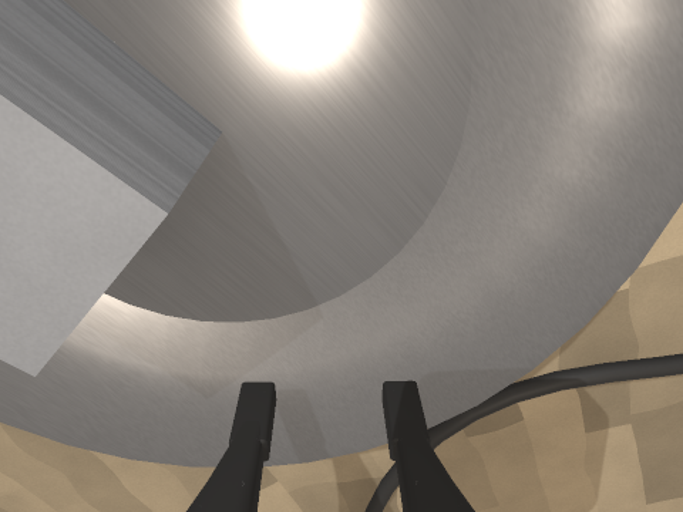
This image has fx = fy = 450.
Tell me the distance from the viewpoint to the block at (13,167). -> 63 mm
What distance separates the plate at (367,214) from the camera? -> 122 mm
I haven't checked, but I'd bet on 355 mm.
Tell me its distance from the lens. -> 122 mm
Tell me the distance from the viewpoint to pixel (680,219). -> 133 mm
